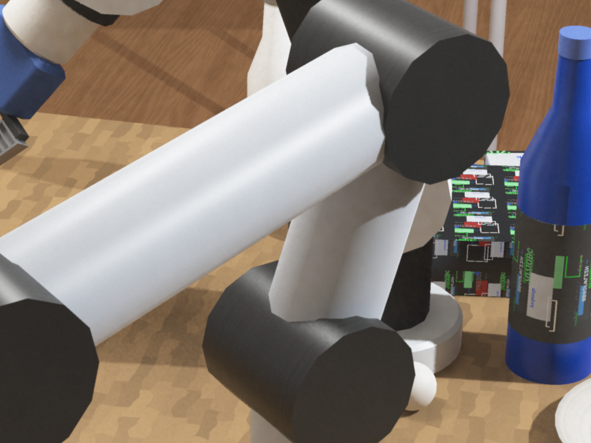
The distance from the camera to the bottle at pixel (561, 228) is 153 cm.
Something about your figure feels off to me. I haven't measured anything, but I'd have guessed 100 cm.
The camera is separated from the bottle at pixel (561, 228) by 153 cm.
